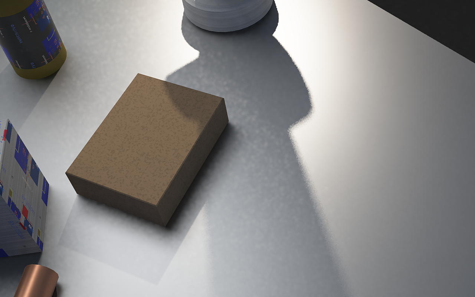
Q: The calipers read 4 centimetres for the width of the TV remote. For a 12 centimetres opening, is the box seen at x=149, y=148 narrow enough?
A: yes
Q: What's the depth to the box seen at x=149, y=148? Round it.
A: 56 centimetres
